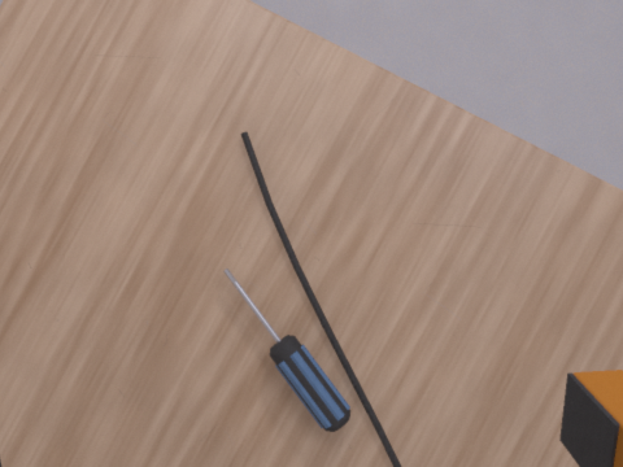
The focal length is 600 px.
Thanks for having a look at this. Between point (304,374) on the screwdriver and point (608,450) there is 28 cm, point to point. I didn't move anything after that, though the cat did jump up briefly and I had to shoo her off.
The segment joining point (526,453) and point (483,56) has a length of 118.5 cm.
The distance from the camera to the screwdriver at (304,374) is 38.1 cm.
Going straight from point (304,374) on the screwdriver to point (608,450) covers 28 cm.
